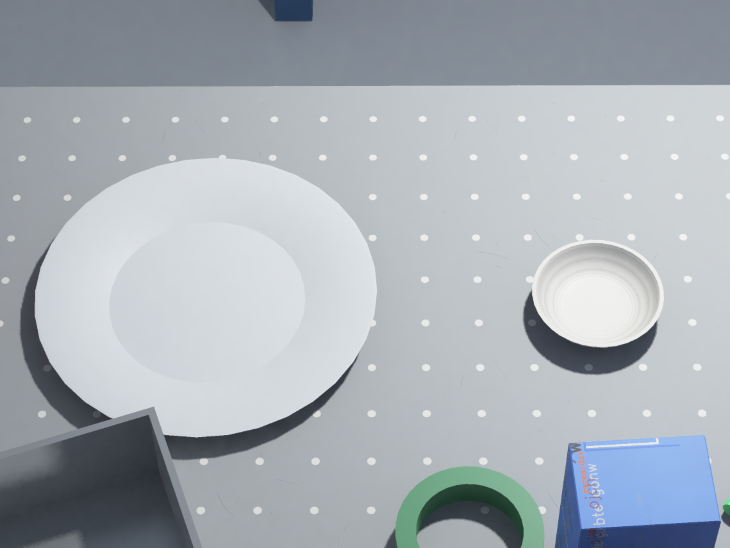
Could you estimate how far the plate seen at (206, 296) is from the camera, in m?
1.57 metres.
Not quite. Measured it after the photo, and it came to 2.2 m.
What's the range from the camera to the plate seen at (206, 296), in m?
2.2 metres.
